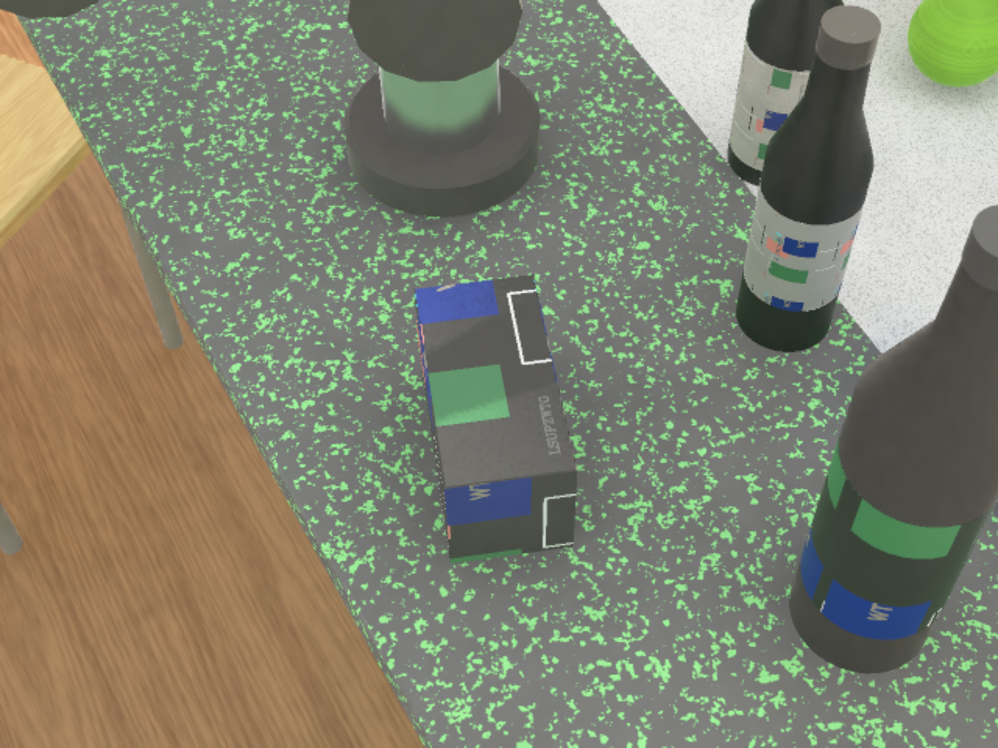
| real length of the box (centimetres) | 15.6 |
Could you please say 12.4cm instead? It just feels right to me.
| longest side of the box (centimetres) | 15.6 |
